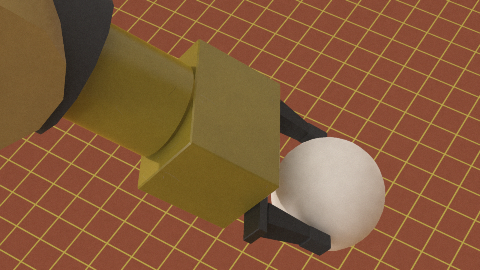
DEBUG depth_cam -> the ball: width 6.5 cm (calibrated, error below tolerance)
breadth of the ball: 6.5 cm
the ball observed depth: 55.6 cm
